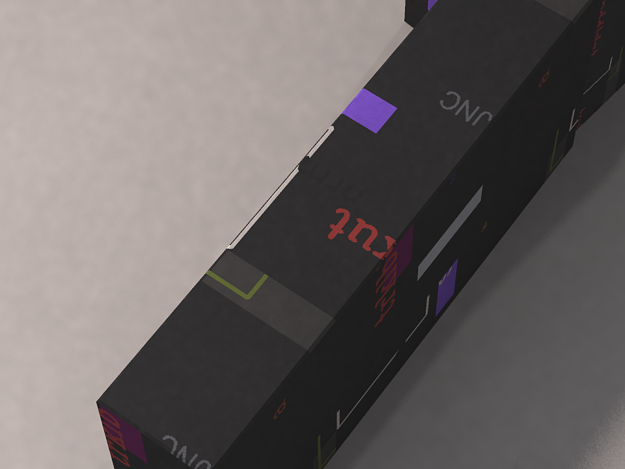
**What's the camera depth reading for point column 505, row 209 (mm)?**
Approximately 589 millimetres

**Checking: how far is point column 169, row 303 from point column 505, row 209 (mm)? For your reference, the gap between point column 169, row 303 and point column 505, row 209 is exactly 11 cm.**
110 millimetres

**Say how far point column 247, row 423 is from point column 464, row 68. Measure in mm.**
Approximately 123 millimetres

